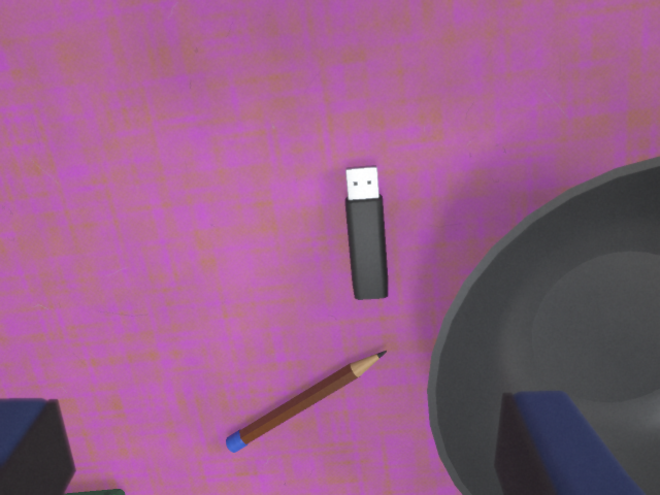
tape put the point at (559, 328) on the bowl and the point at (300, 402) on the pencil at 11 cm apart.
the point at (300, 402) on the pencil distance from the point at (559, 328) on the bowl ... 11 cm
